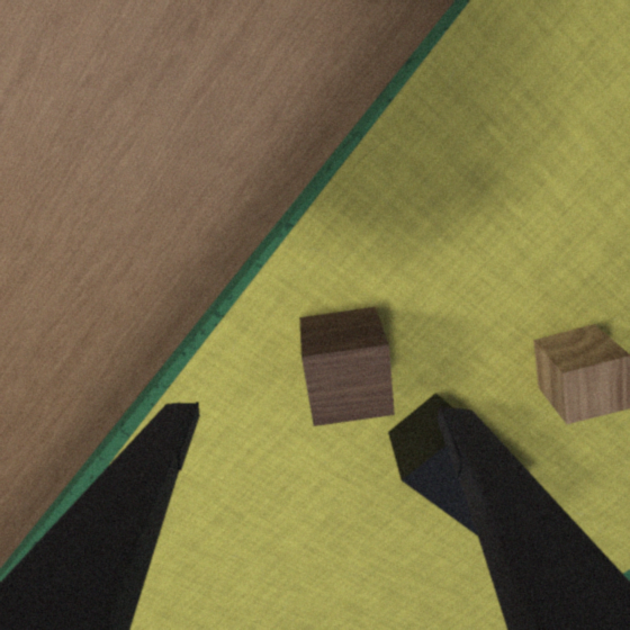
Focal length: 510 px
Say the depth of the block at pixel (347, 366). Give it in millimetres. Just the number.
236
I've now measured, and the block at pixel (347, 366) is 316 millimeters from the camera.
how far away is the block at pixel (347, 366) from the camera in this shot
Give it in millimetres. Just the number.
316
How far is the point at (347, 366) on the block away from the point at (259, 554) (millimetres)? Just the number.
252
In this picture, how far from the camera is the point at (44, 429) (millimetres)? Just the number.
1829
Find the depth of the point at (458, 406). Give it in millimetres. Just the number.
402
